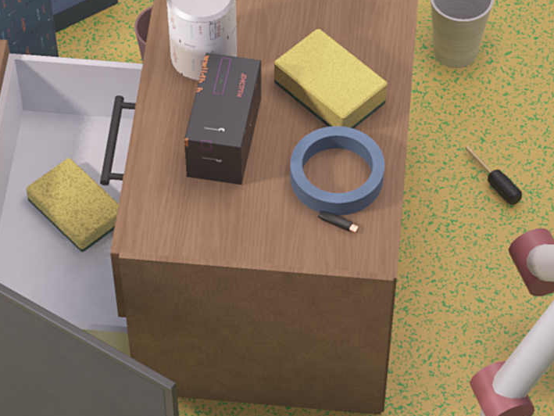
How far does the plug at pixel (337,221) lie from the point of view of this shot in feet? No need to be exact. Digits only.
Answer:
7
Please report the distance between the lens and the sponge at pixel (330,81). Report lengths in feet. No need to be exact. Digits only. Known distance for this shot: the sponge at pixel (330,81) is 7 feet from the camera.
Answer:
7
